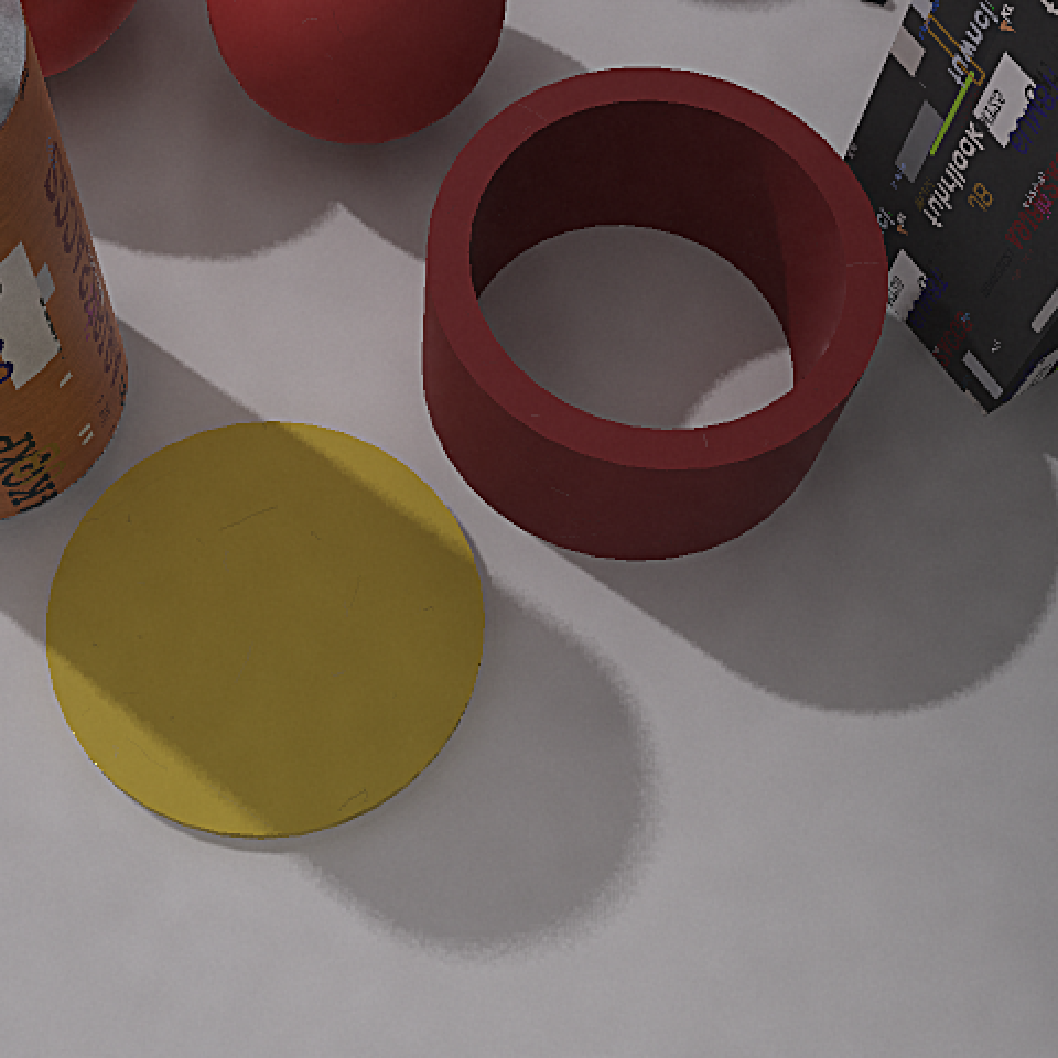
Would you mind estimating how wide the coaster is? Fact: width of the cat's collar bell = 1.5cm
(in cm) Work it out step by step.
Depth ≈ 35.3 cm
Endpoints: (47, 630), (483, 630)
Span in pixels = 483 - 47 = 436 px
Focal length ≈ 1700 px
True span = depth × span in pixels / focal length = 35.3 × 436 / 1700 = 9.1 cm
